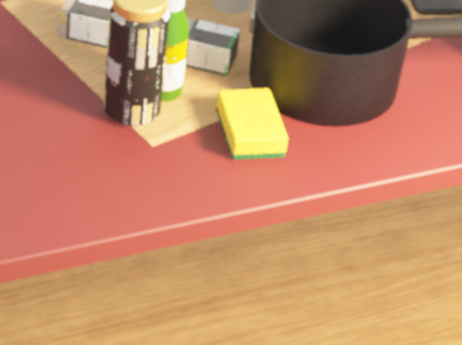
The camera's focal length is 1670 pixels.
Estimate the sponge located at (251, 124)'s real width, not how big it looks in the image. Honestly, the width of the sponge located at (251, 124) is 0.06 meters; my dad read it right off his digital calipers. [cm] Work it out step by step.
Physical size = 6.0 cm (your figure)
Answer: 6.0 cm
